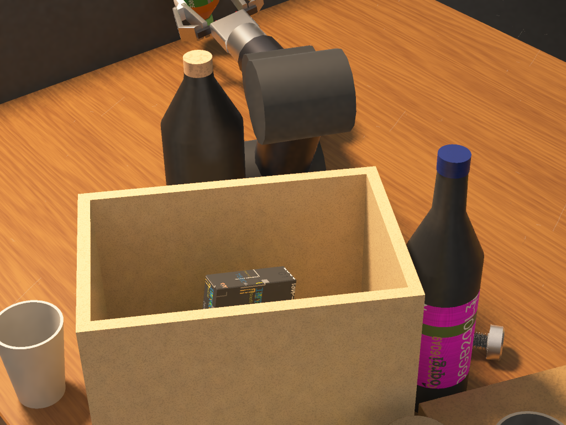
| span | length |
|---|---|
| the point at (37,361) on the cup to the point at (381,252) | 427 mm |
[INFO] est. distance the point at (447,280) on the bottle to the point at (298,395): 207 mm
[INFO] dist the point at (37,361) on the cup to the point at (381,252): 427 mm
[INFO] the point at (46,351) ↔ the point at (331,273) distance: 364 mm
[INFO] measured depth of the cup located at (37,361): 1251 mm
